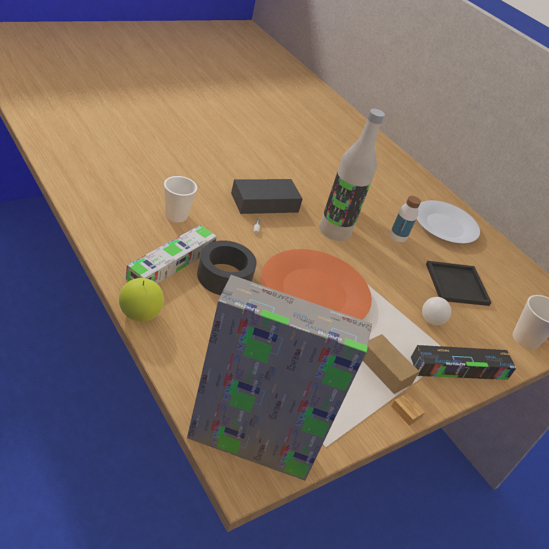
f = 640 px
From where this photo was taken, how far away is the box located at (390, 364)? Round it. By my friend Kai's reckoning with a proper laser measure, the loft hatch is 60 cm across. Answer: 113 cm.
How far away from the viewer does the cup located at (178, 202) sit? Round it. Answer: 131 cm.
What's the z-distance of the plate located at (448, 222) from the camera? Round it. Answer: 159 cm.
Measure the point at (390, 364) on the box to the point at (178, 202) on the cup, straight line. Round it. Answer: 54 cm.
